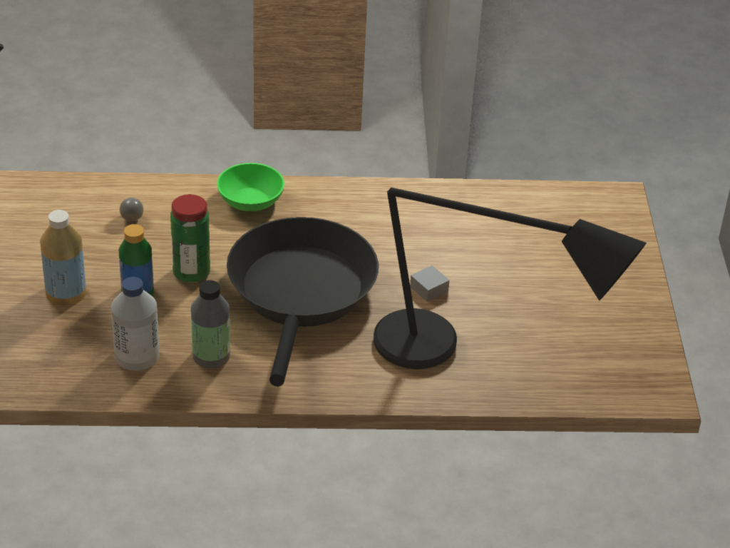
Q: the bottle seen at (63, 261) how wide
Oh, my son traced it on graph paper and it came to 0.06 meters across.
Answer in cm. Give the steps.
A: Actual size ≈ 6.0 cm (as stated)
So the width is 6.0 cm.
